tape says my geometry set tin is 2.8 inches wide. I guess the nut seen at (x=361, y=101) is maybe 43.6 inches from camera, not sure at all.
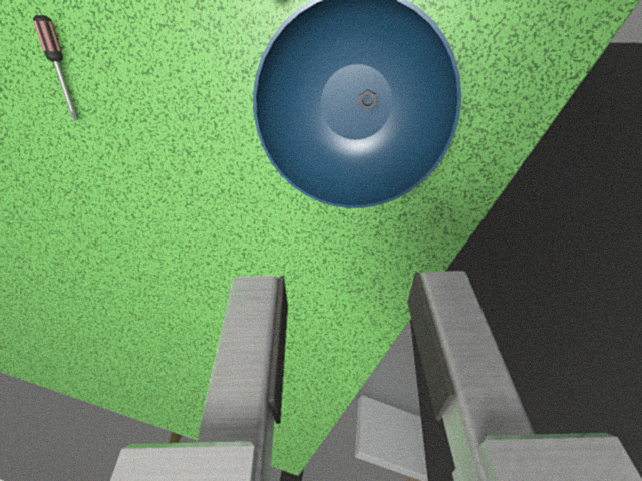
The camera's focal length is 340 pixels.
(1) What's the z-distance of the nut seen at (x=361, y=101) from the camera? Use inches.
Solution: 13.1 inches
